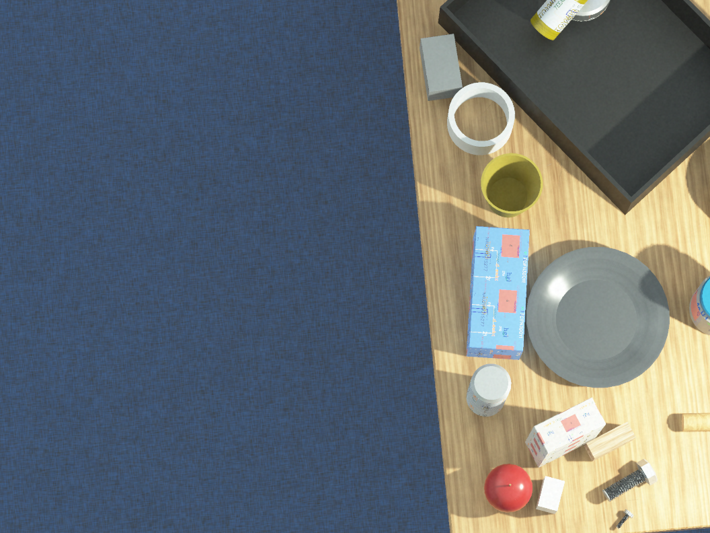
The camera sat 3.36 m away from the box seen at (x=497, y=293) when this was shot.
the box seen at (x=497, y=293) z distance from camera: 3.36 m
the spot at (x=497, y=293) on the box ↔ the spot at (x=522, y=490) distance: 0.27 m
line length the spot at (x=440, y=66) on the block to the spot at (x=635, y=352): 0.48 m
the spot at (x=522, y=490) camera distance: 3.33 m
